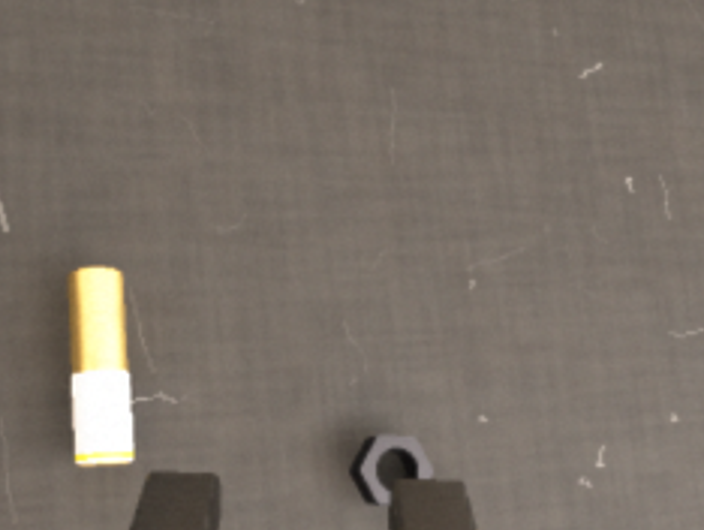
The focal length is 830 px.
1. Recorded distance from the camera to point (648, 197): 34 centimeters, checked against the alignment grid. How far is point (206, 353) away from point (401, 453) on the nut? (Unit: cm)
7.2
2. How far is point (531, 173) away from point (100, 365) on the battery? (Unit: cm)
17.6
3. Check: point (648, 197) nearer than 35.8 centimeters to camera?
yes
